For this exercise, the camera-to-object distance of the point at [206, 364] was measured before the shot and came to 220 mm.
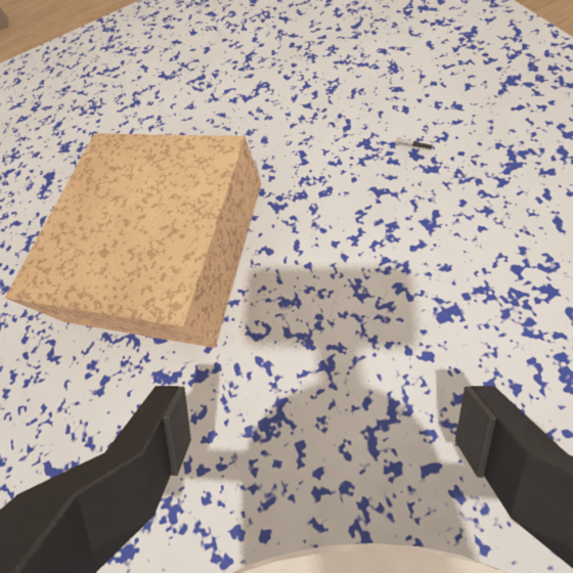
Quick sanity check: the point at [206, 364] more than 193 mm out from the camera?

Yes.

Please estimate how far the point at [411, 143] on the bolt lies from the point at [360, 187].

The 3D distance between the point at [411, 143] on the bolt and the point at [360, 187] comes to 53 mm.

